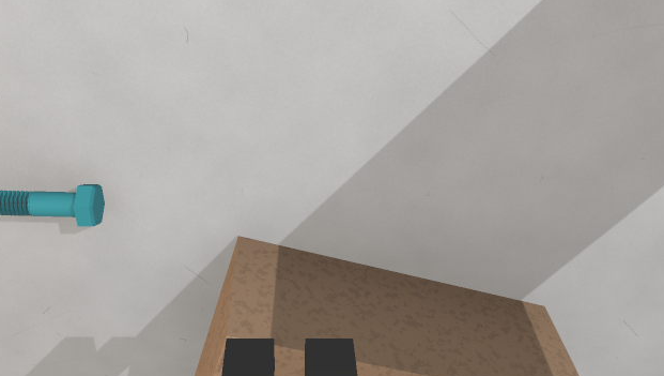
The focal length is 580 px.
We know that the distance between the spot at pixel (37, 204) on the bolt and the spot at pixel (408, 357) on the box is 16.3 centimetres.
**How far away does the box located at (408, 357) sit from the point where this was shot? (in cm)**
Approximately 23.4 centimetres

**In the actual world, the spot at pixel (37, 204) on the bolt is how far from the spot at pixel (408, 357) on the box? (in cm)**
16.3 centimetres

